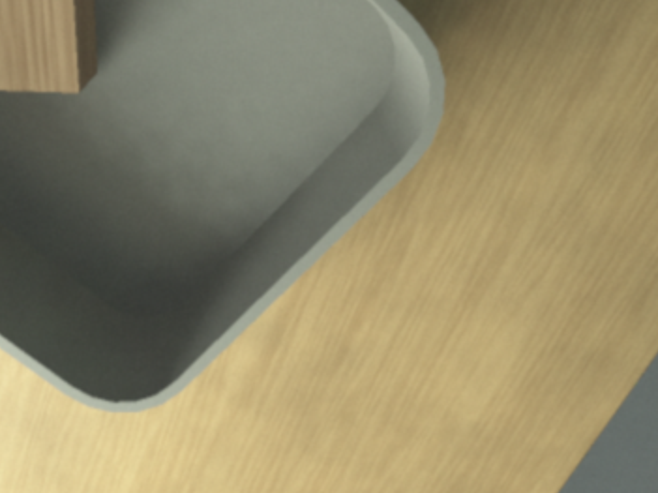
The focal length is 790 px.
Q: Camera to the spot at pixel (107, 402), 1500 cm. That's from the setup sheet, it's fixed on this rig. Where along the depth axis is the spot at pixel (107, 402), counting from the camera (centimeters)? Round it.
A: About 24 cm, going by the photo. Is 1500 cm a typo?
